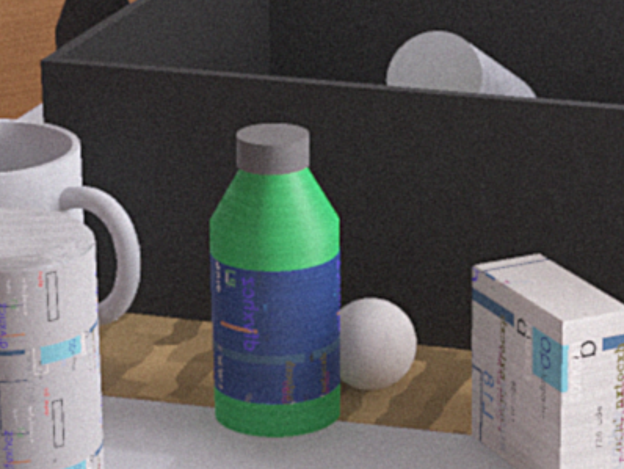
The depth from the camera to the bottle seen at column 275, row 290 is 113.7 centimeters.
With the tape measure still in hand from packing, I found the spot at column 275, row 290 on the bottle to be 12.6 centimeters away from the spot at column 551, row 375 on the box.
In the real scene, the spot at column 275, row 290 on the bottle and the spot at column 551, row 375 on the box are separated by 12.6 centimeters, point to point.
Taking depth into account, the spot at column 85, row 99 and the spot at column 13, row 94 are 99.5 centimeters apart.
